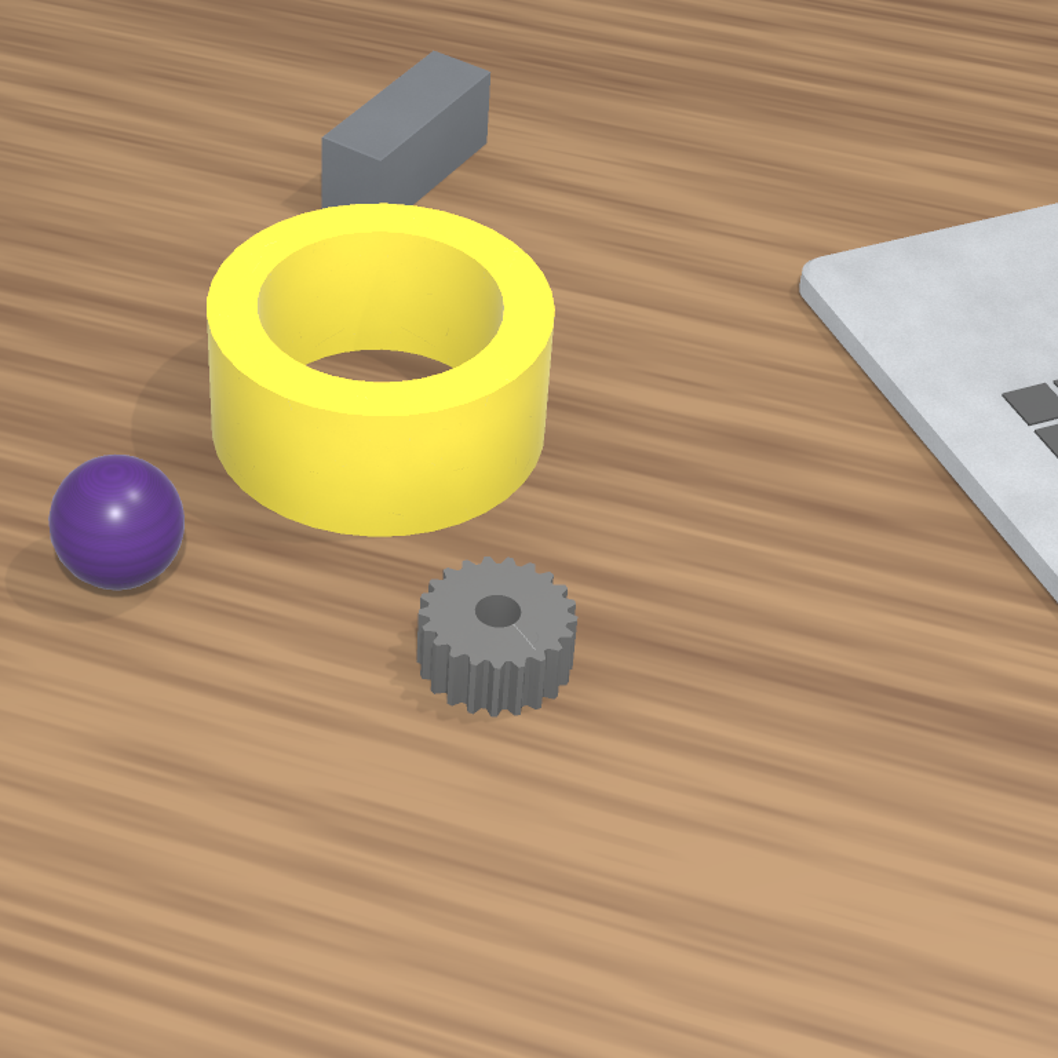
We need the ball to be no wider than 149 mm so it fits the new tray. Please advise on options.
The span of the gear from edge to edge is 44 mm.
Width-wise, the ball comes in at 39 mm.
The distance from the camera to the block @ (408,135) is 825 mm.
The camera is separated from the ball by 676 mm.
